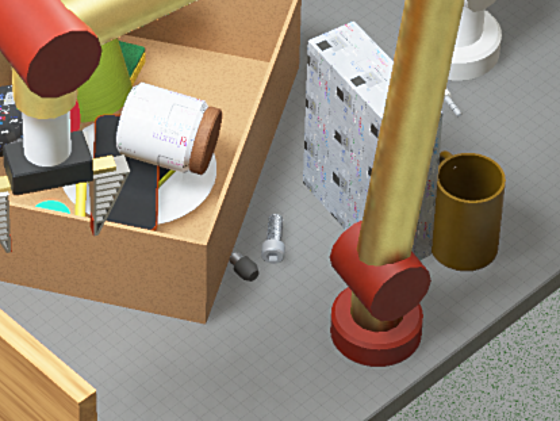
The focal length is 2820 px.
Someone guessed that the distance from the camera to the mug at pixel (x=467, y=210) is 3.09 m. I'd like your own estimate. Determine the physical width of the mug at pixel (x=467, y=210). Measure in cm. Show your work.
Depth ~ 292.3 cm
Edges: (436, 209), (501, 214)
Apparent size = sqrt((501 - 436)**2 + (214 - 209)**2) = 65 px
Actual size = depth * apparent size / focal length = 292.3 * 65 / 2820 = 6.7 cm
